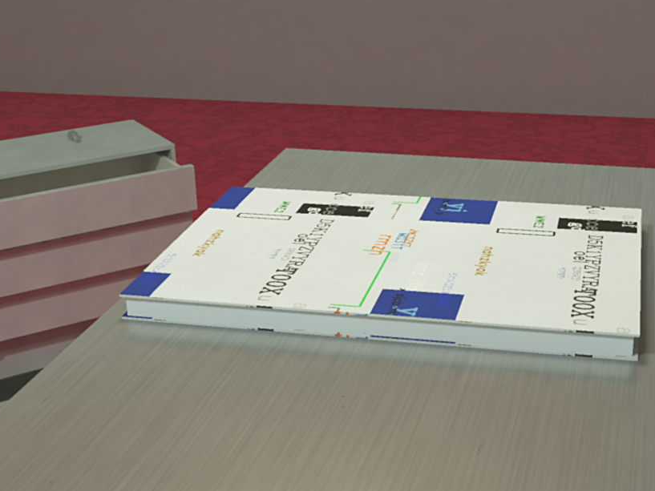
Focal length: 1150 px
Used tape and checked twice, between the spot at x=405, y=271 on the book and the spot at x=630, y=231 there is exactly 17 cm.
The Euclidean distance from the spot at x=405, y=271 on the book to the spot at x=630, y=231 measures 17 cm.
